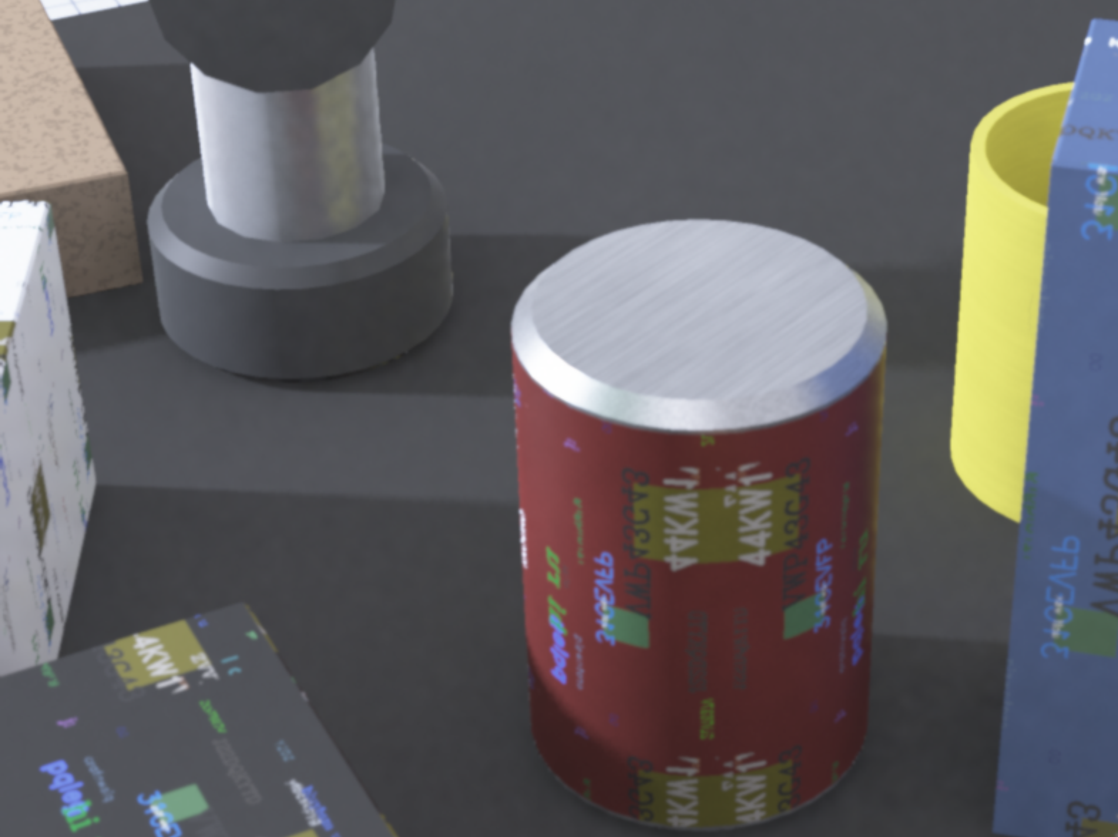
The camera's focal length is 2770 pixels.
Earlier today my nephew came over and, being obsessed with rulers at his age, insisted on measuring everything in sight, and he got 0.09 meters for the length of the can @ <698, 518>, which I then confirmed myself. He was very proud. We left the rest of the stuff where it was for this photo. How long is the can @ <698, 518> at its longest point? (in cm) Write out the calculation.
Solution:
True span = 9.0 cm (as stated)
There's nothing to calculate: the length is 9.0 cm.
